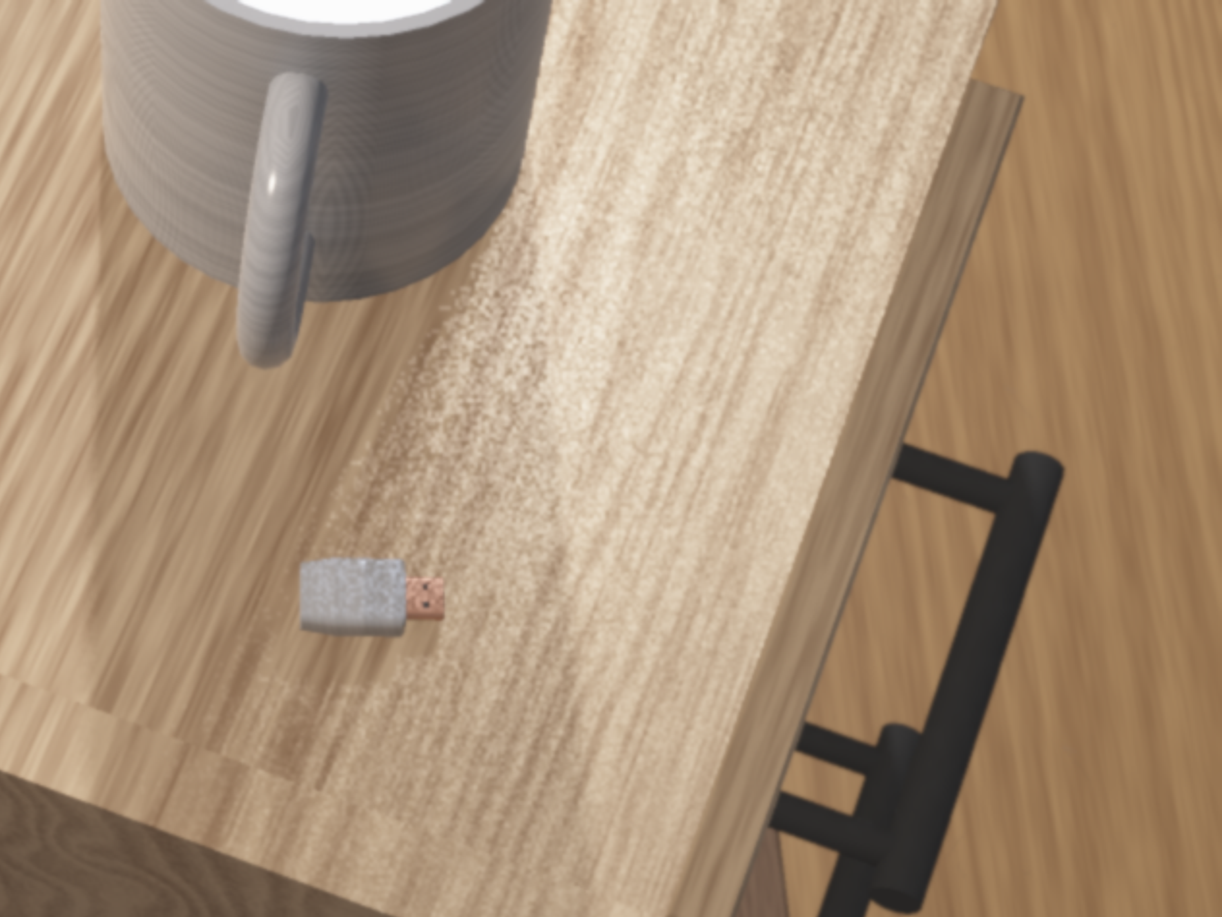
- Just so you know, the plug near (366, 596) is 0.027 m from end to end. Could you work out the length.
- 0.027 m.
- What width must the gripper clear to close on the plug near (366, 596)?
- 0.015 m.
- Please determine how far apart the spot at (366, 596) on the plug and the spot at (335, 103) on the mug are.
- 0.091 m.
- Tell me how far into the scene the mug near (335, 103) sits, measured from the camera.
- 0.601 m.
